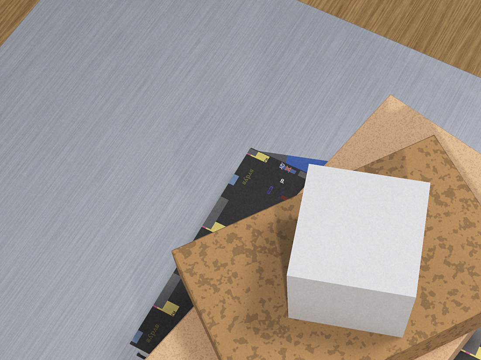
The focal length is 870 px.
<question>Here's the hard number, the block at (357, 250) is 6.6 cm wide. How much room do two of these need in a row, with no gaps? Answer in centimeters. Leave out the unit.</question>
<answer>13.2</answer>
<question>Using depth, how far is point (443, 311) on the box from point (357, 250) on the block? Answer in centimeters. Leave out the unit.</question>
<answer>8.5</answer>
